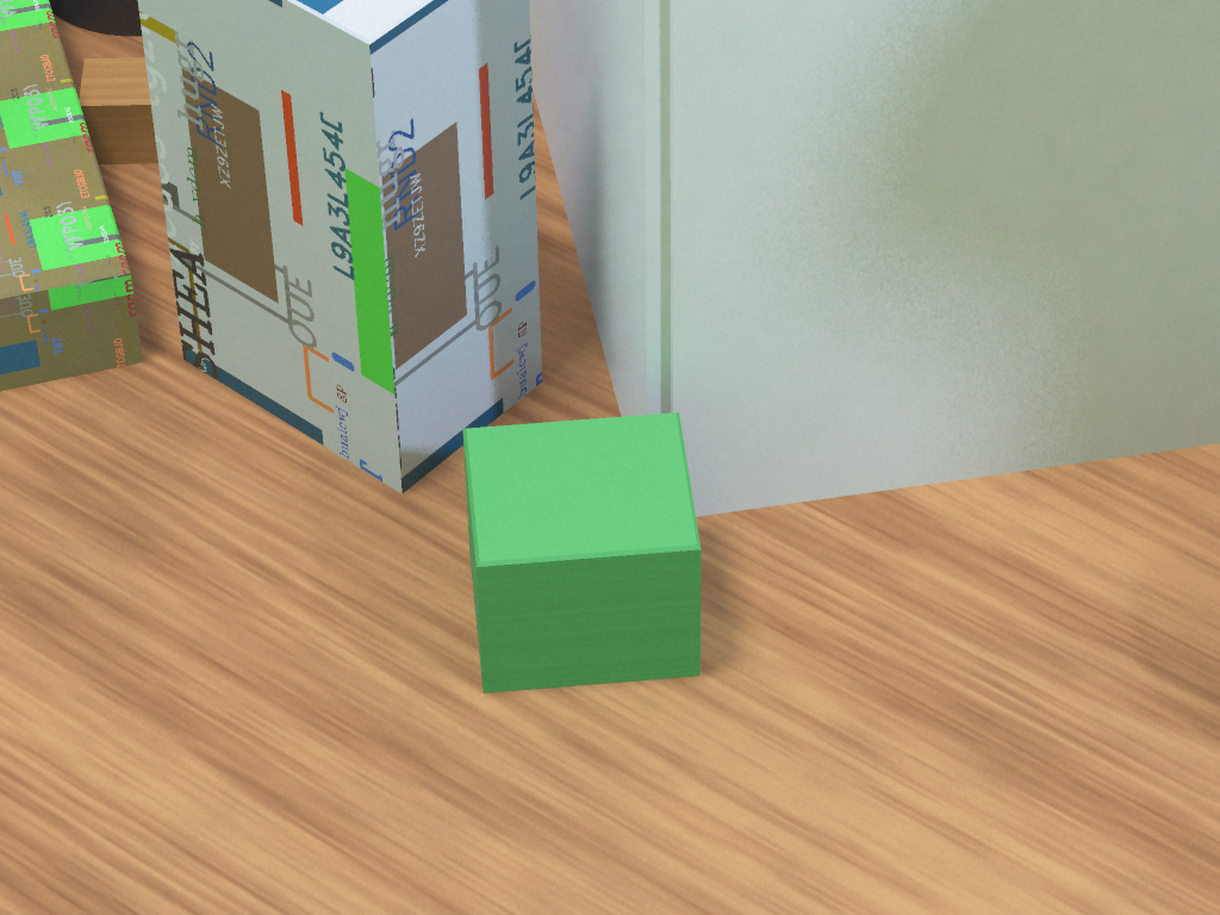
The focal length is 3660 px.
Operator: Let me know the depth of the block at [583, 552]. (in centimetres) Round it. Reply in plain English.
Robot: The range from the camera to the block at [583, 552] is 95 cm.
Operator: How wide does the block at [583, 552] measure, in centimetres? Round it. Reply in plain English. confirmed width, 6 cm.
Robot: The true width of the block at [583, 552] is 6 cm.
